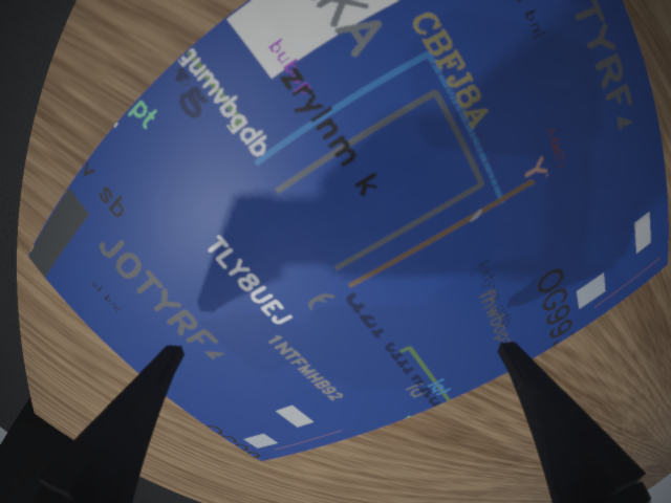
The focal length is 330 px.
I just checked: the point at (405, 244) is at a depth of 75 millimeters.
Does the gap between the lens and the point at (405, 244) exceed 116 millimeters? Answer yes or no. No
